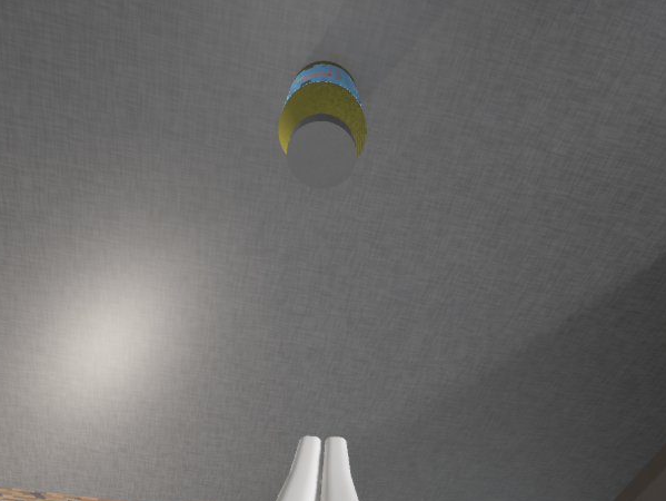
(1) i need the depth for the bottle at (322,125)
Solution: 0.187 metres
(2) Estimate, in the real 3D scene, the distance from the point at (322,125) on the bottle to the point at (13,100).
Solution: 0.238 metres
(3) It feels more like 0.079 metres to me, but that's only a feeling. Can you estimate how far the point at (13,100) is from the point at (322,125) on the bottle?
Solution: 0.238 metres
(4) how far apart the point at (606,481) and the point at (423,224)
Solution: 0.411 metres
